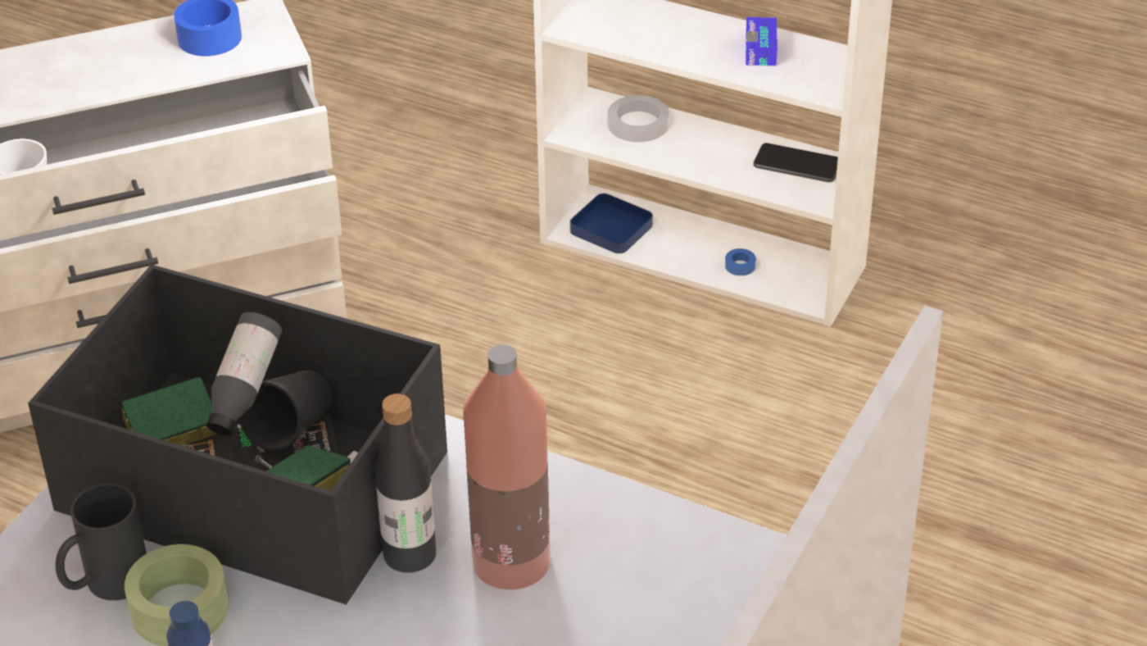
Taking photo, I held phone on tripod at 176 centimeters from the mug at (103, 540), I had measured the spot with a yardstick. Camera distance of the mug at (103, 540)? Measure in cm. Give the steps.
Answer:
Depth ≈ 176.0 cm, as given
No estimate is needed, so the answer is 176.0 cm.
